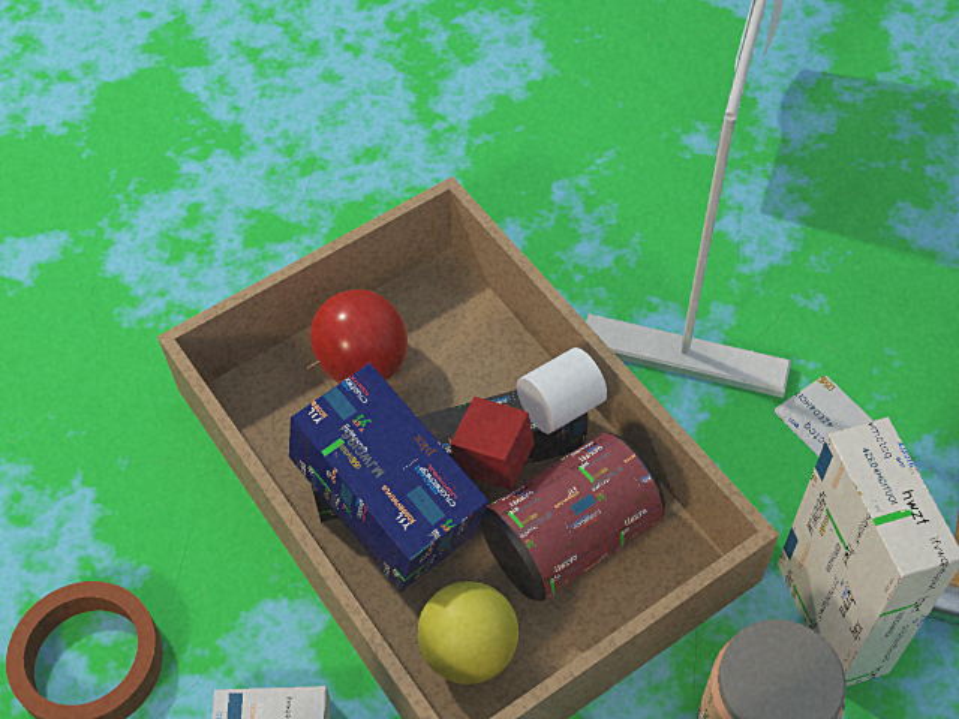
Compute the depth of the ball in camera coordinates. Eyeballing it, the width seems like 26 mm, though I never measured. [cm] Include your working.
True size ≈ 6.4 cm
Opposite edges: (418, 632), (517, 632)
Apparent size = 517 - 418 = 99 px
Focal length ≈ 1350 px
Distance = focal length * true size / apparent size = 1350 * 6.4 / 99 = 87.3 cm
